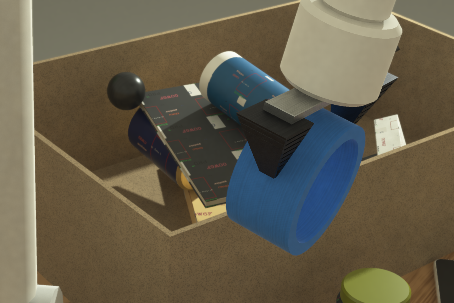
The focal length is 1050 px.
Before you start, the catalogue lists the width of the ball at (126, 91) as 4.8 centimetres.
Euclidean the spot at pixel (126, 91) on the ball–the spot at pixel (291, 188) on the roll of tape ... 66.1 centimetres
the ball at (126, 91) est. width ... 4.8 centimetres
